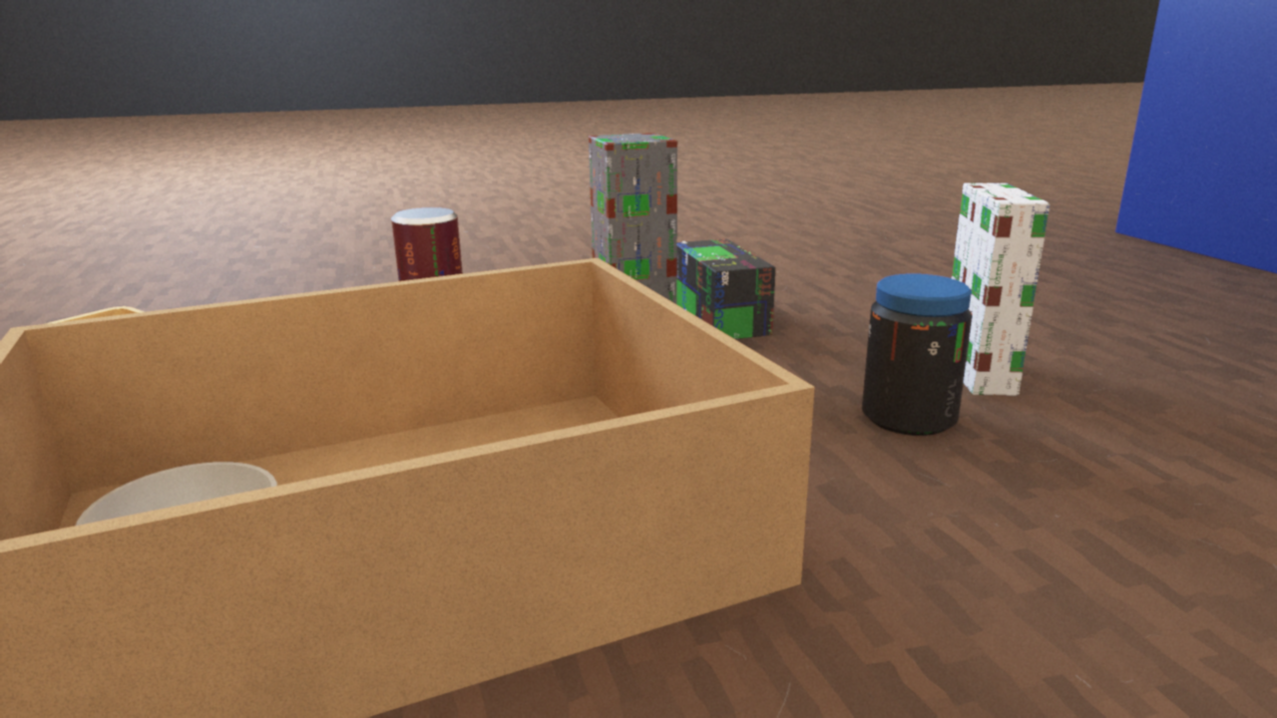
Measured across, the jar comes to 7 centimeters.
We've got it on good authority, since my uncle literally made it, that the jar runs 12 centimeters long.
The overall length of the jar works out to 12 centimeters.
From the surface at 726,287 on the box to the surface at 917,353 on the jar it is 25 centimeters.
